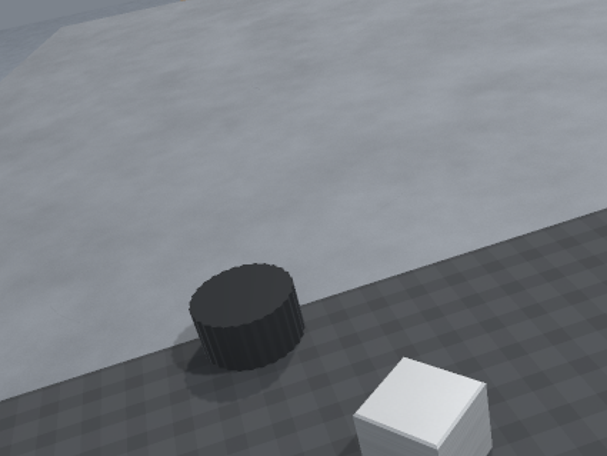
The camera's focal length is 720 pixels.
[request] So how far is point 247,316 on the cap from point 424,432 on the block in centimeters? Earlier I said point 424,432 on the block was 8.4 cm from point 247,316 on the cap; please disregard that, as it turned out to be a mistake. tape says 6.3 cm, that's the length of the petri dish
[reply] About 9.5 centimetres
